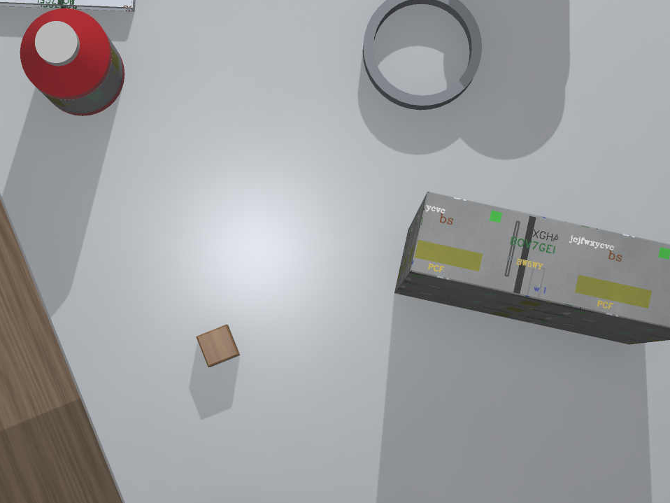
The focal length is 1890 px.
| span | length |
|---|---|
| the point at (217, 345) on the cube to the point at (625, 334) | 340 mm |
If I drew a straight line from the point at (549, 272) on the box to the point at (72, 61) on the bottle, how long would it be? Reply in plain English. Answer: It comes to 434 mm.
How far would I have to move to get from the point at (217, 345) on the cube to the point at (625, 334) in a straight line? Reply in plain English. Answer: That's given as 340 mm.
